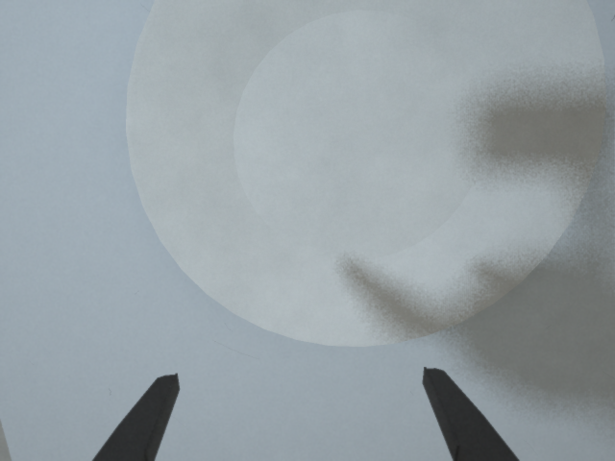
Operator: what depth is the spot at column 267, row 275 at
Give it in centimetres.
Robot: 27.7 cm
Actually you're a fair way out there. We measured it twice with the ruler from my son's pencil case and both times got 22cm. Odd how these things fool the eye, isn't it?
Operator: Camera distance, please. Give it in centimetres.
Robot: 22 cm
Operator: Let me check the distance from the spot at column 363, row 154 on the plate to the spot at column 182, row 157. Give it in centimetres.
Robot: 8.4 cm
